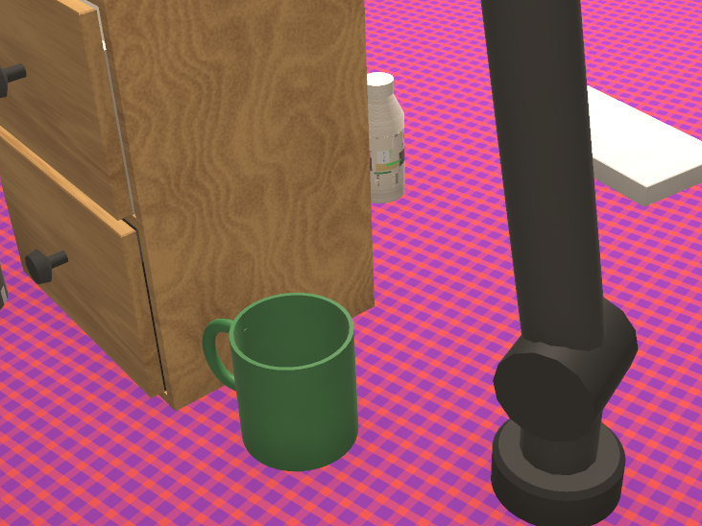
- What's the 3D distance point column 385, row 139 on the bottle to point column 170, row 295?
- Approximately 326 mm
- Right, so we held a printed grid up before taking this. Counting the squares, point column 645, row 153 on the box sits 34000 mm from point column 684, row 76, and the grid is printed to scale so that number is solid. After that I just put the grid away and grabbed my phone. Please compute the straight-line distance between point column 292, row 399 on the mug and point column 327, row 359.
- Approximately 37 mm
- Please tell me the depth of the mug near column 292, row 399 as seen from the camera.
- Approximately 711 mm
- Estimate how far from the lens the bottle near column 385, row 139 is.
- Approximately 1000 mm
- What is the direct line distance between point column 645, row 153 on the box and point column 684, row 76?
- Roughly 240 mm. The 34000 mm figure must have the wrong number or unit.
